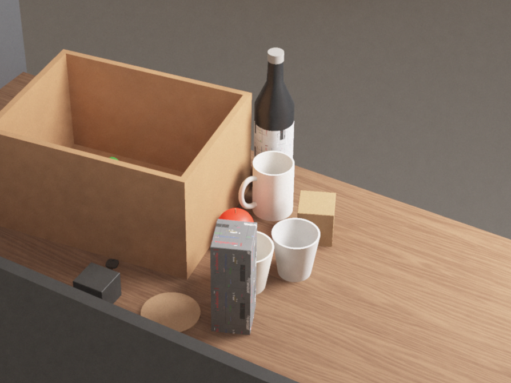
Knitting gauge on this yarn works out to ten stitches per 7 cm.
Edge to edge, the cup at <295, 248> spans 7 cm.
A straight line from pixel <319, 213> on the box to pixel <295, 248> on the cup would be 12 cm long.
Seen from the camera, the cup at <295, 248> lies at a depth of 221 cm.
